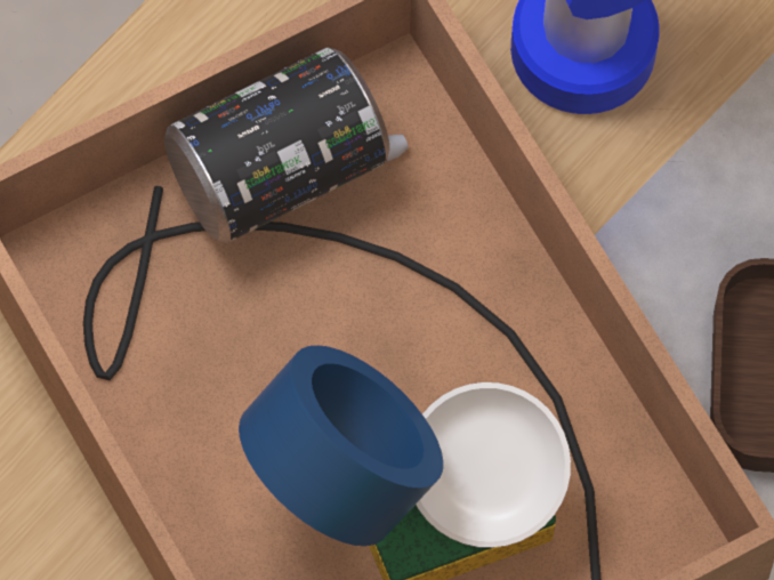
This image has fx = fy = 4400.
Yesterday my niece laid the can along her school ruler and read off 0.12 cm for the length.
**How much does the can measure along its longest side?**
About 0.12 meters, going by the photo. Is 0.12 cm a typo?

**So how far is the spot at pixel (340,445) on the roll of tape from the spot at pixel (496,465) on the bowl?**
Around 0.13 meters.

